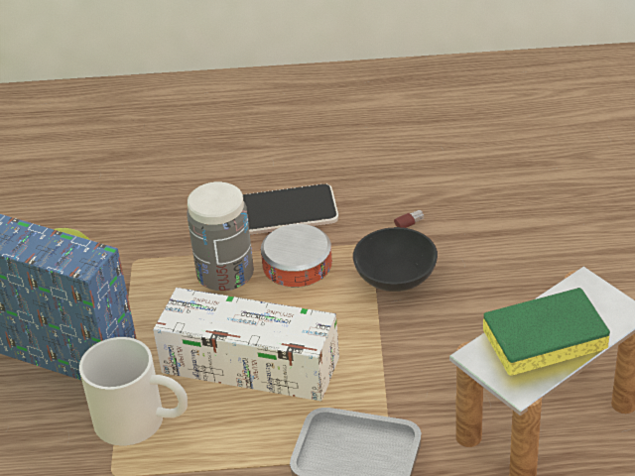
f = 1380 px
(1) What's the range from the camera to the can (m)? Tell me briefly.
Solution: Its depth is about 1.65 metres.
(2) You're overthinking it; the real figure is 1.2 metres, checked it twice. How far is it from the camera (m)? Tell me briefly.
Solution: It's 1.2 metres away.
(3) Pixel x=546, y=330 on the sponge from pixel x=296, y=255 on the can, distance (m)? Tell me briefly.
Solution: I get 0.29 metres.
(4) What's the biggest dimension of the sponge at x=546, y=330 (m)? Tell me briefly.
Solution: 0.08 metres.
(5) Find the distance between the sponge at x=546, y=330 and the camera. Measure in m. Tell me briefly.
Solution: 1 metre from the camera.
